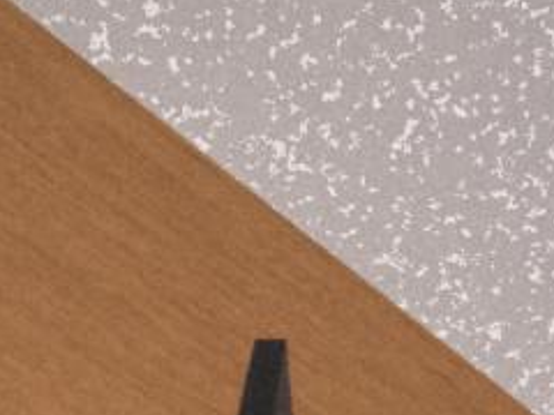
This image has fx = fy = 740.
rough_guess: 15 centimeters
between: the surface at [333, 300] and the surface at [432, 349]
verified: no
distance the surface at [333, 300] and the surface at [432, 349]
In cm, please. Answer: approx 19.1 centimeters
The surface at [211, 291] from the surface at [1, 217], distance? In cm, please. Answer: It's about 33.5 centimeters.
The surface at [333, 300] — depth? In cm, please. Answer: Depth: 118.9 centimeters.
